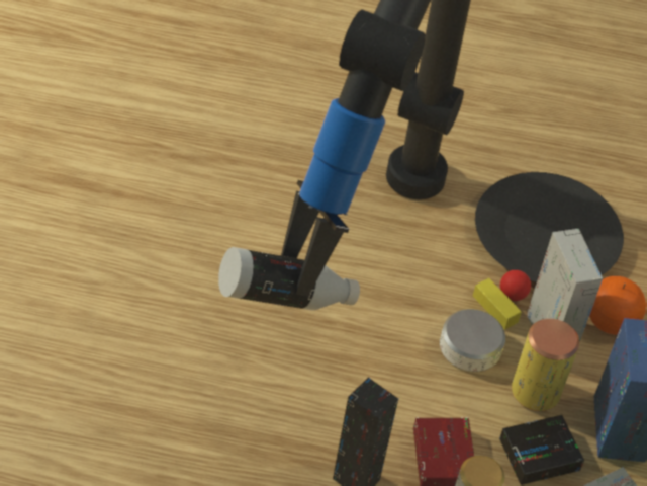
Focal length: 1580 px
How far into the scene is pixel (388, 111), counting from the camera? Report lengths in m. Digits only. 2.42
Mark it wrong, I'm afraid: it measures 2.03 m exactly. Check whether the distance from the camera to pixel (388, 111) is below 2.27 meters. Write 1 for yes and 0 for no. 1
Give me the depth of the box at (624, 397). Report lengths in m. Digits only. 1.63
